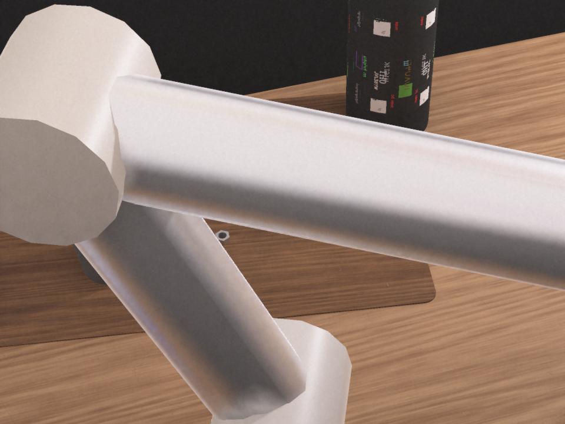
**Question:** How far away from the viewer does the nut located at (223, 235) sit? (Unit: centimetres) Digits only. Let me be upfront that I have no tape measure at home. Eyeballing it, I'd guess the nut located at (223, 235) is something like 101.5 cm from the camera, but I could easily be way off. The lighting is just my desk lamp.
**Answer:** 109.2

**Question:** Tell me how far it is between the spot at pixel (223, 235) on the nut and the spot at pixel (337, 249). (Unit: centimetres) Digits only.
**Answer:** 11

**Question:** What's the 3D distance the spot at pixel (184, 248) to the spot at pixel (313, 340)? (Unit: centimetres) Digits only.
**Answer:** 15.5

